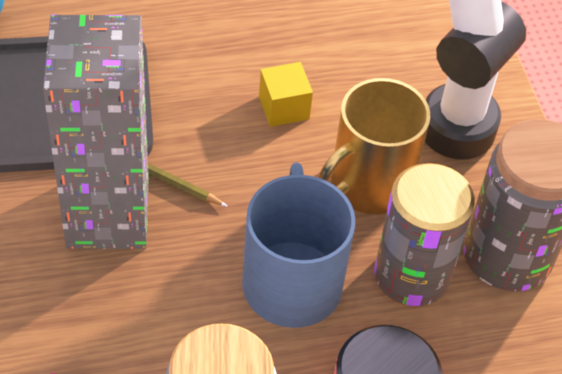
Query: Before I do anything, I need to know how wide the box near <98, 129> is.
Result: 3 inches.
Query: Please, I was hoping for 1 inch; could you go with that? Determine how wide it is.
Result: 3 inches.
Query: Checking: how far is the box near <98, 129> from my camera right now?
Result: 37.4 inches.
